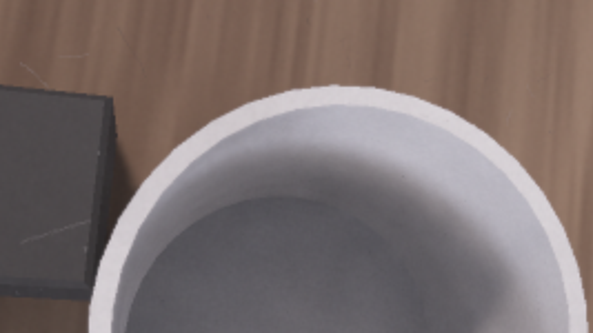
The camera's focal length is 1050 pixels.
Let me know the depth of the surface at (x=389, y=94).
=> 16.5 cm, roughly.
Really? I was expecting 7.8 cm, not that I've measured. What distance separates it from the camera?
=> Around 16.5 cm.
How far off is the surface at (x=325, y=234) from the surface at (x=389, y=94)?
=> Somewhere around 8.9 cm.
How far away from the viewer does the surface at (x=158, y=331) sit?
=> Roughly 24.1 cm from the viewpoint.
